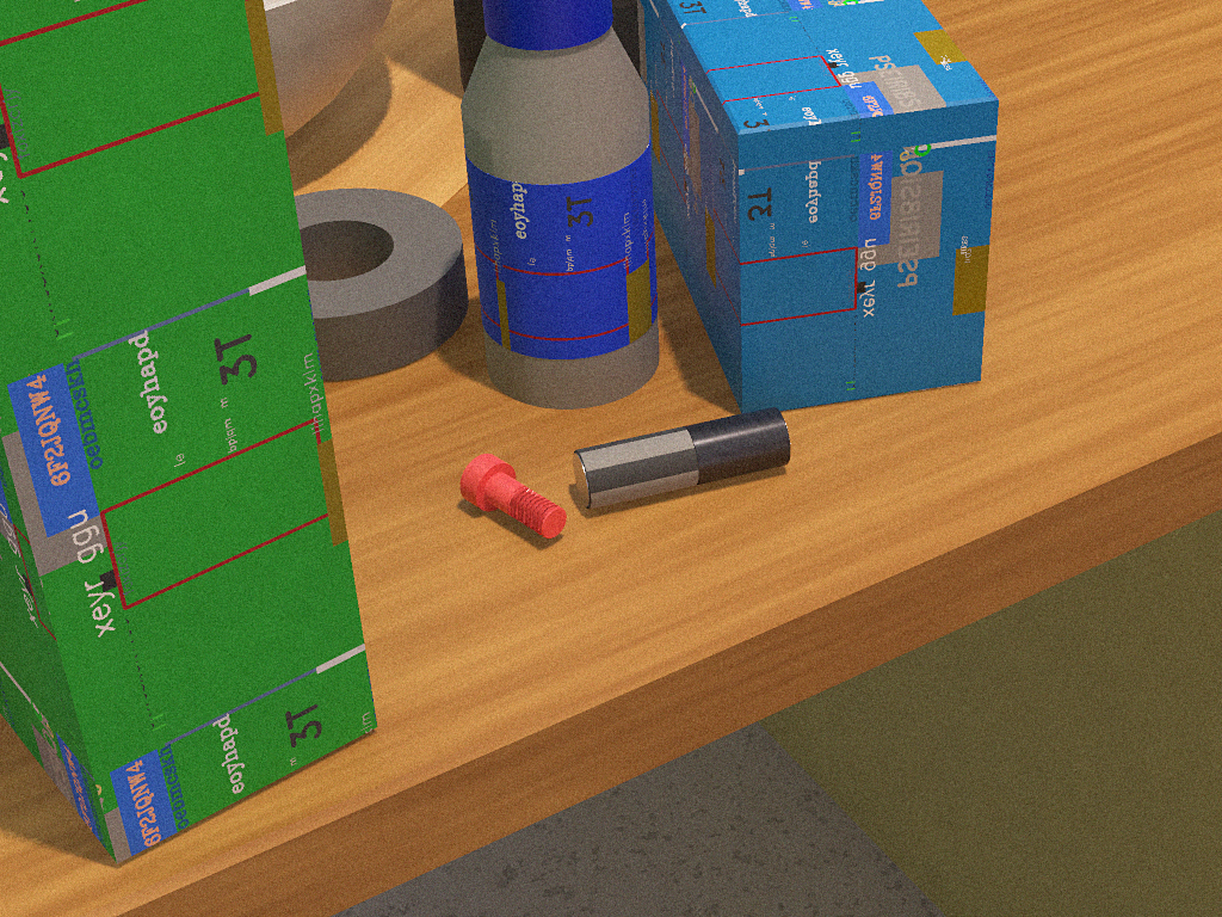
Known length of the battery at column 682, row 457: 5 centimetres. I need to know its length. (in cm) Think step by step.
Real size ≈ 5.0 cm (your figure)
No estimate is needed, so the answer is 5.0 cm.
